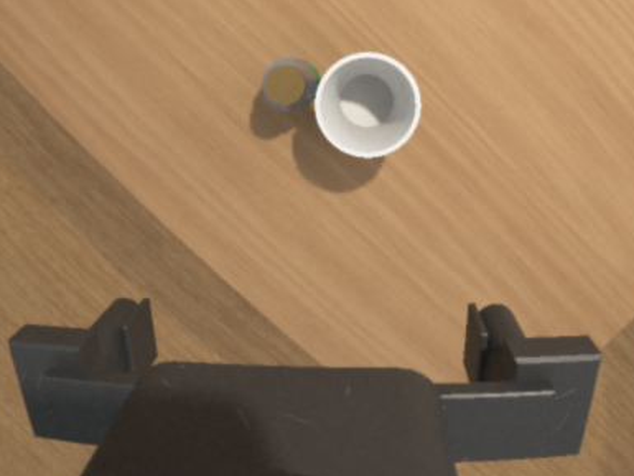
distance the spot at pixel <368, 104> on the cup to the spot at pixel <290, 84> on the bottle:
10.3cm
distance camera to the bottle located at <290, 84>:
41.5cm
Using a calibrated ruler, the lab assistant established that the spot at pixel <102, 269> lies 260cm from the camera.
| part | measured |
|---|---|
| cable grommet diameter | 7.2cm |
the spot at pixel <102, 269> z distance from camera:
260cm
